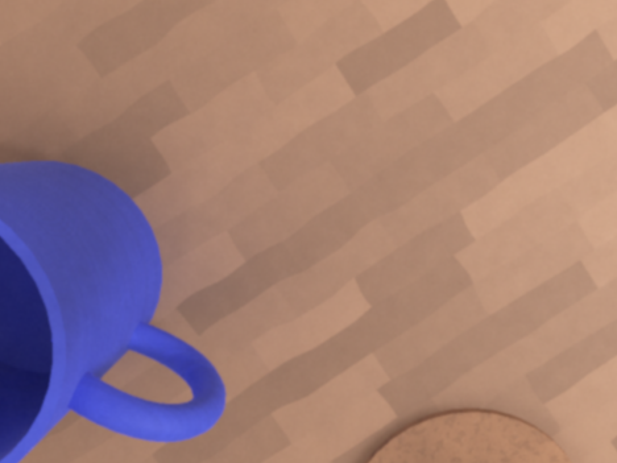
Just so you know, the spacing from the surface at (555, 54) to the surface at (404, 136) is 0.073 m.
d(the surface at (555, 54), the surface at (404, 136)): 0.073 m.
